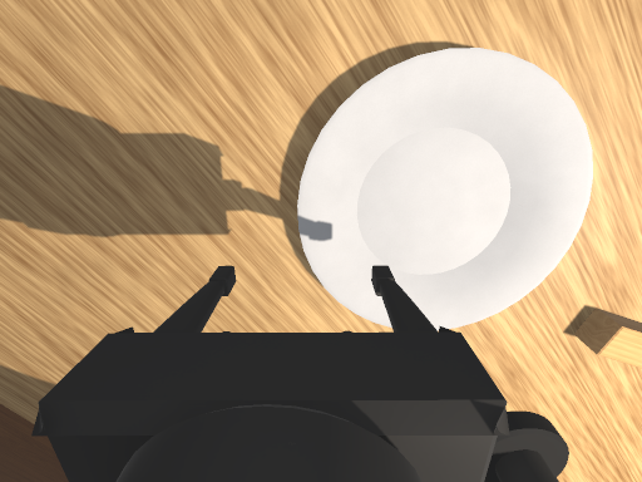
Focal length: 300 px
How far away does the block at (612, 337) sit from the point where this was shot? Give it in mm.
217
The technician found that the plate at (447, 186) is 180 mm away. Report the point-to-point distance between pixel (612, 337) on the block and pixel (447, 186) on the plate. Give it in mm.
152
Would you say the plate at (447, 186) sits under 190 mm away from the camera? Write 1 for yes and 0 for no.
1
